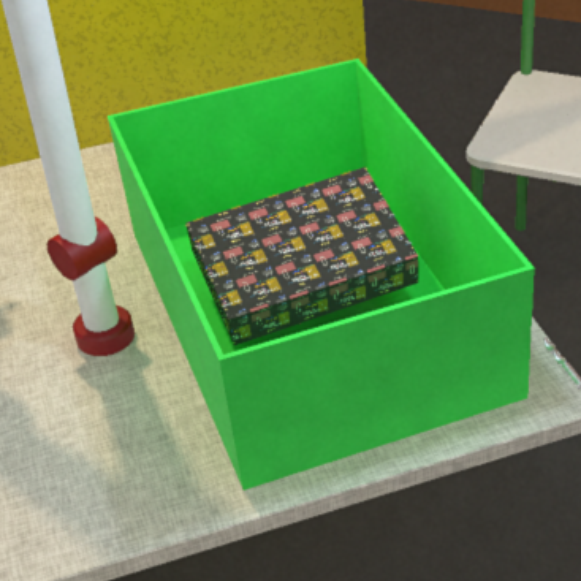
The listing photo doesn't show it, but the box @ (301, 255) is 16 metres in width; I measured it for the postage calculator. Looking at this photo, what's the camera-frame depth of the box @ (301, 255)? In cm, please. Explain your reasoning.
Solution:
16 metres can't be right, so I'll go by the picture.
True size ≈ 28.2 cm
Edge pixels: (207, 285), (396, 220)
Size in the image = √((396 − 207)² + (285 − 220)²) = 200 px
Focal length ≈ 1190 px
Depth = focal length × true size / size in the image = 1190 × 28.2 / 200 = 167.8 cm
